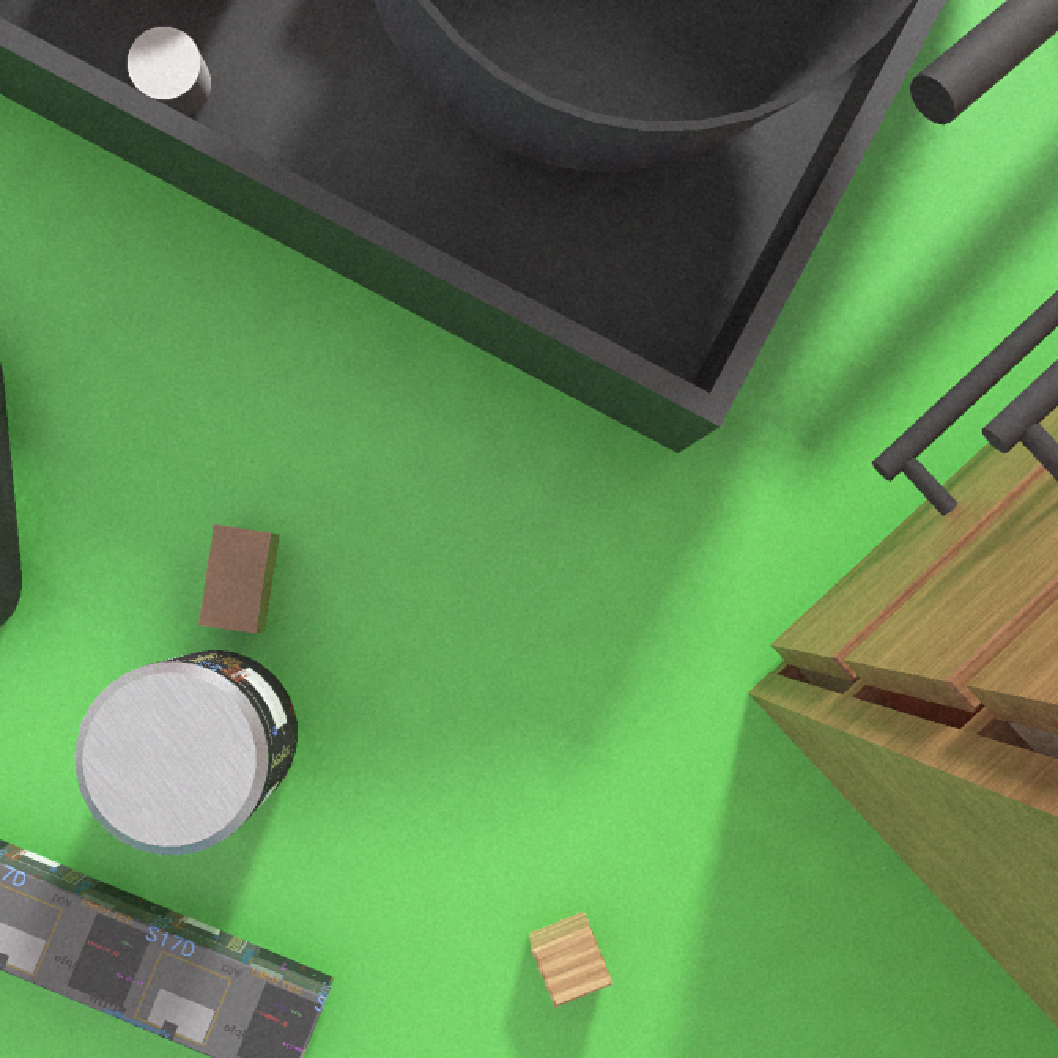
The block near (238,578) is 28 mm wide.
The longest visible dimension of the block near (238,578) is 43 mm.
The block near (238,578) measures 28 mm across.
